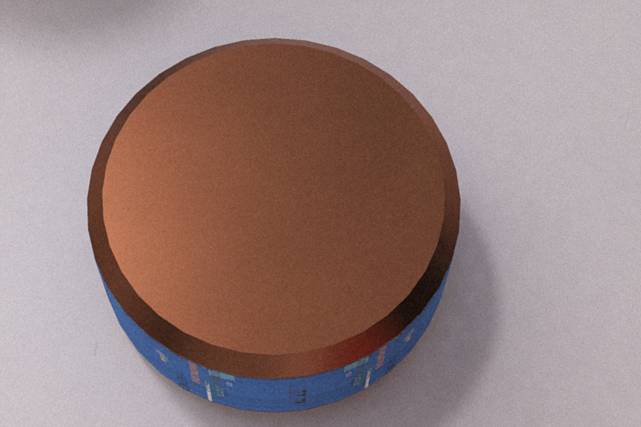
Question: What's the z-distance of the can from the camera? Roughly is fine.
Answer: 12 in.

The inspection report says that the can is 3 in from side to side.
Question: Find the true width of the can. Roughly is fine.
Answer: 3 in.

